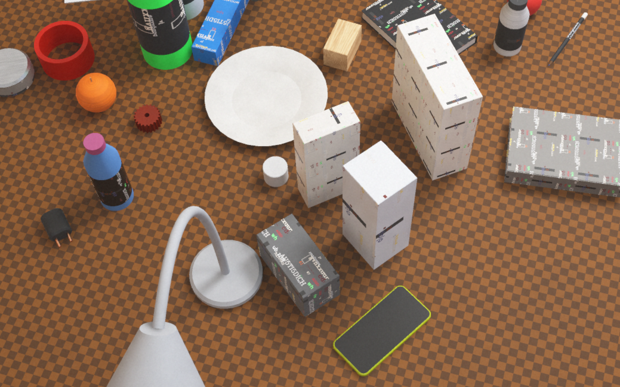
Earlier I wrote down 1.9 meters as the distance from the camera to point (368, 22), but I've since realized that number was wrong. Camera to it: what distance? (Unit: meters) 1.64
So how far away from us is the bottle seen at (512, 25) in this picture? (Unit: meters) 1.53
